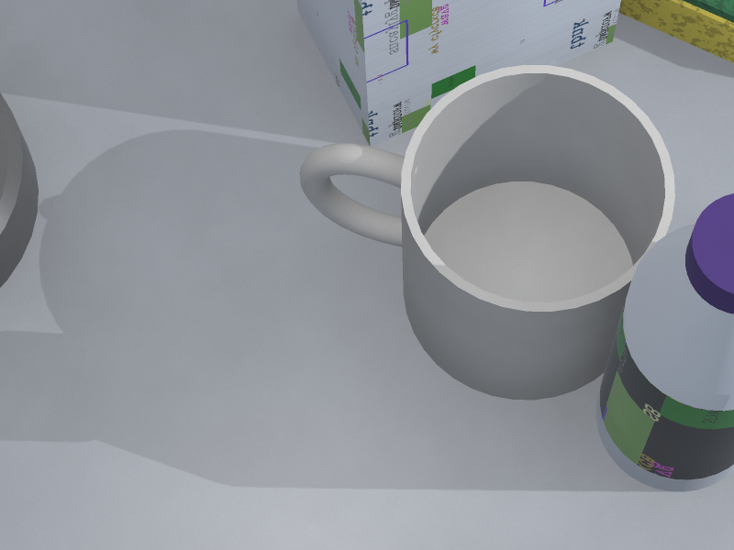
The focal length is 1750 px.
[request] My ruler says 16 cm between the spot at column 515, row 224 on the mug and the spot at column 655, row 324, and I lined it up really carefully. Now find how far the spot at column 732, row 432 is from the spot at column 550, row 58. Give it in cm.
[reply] 20.5 centimetres.
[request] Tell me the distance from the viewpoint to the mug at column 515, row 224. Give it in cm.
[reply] 72.7 centimetres.
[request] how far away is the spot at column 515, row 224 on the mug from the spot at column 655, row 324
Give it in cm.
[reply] 16 centimetres.
